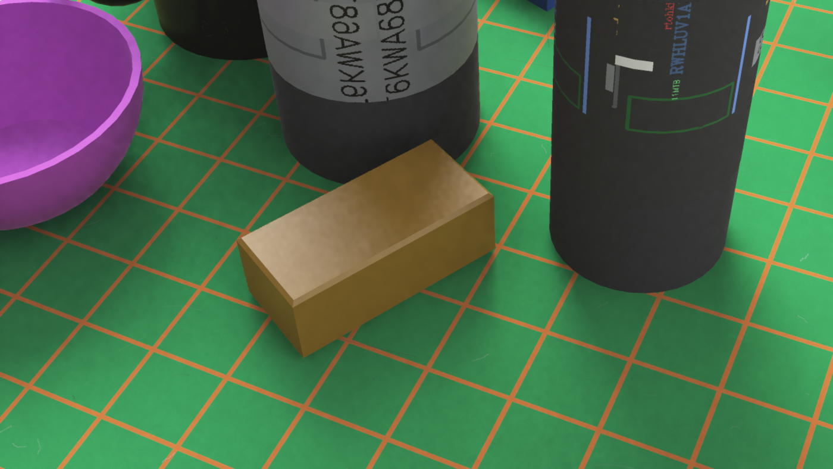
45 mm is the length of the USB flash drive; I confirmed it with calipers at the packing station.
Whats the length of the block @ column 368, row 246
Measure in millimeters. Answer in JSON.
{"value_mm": 81}

